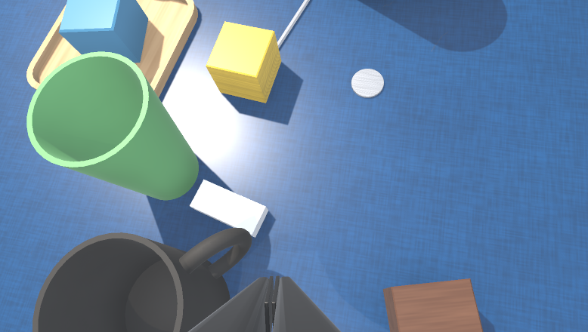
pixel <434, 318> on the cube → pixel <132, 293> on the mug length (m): 0.2
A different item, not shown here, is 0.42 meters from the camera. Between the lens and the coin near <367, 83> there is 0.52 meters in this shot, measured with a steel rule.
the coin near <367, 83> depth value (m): 0.52
